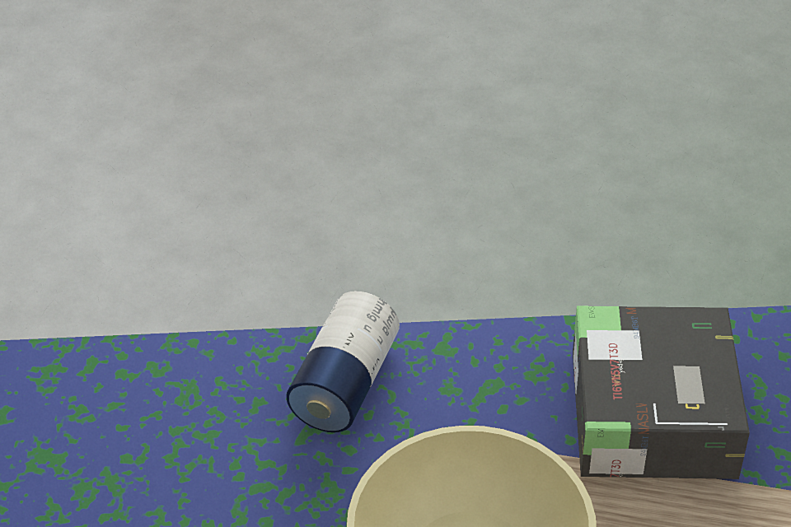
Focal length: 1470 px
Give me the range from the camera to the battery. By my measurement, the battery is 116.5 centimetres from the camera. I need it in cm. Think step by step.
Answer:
Distance = 116.5 cm (from the question)
So the depth is 116.5 cm.
